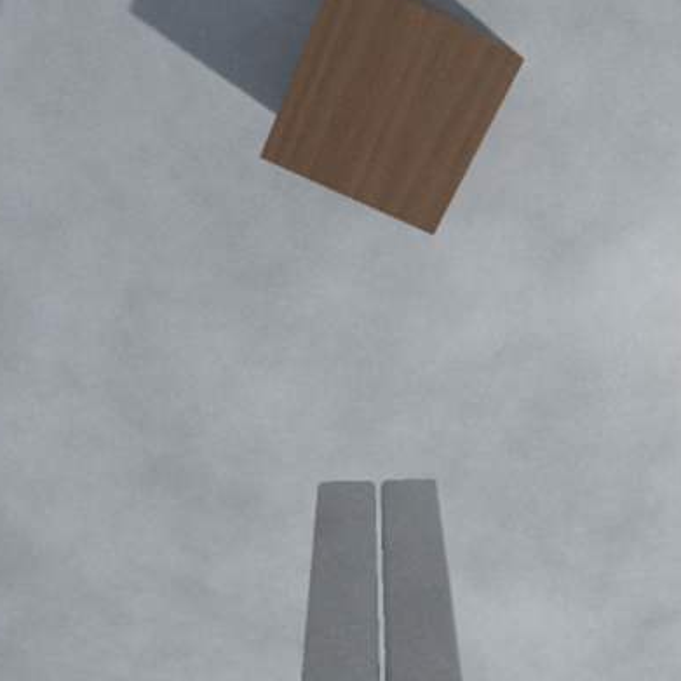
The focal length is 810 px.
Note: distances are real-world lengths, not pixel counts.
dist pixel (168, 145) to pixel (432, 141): 11 centimetres
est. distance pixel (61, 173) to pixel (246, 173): 7 centimetres
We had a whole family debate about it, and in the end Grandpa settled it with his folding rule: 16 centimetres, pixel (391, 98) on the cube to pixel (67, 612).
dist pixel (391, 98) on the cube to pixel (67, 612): 16 centimetres
